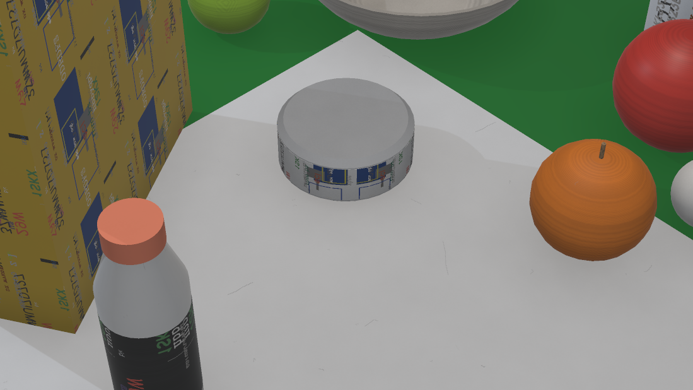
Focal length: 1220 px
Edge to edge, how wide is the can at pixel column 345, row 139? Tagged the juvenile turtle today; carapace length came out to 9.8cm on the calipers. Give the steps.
Depth: about 74.2 cm
Edge pixels: (277, 139), (413, 139)
Size in pixels = 413 - 277 = 136 px
Real size = depth * size in pixels / focal length = 74.2 * 136 / 1220 = 8.3 cm
